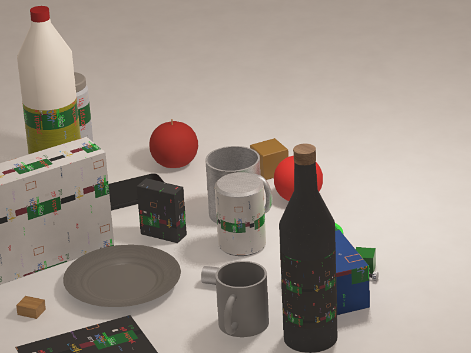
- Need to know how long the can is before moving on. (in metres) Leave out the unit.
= 0.13
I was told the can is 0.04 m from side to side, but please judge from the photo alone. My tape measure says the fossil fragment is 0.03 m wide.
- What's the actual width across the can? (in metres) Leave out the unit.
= 0.07
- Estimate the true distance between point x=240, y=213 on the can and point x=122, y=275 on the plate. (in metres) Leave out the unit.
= 0.2
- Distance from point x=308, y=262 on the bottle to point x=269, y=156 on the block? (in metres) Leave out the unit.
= 0.52
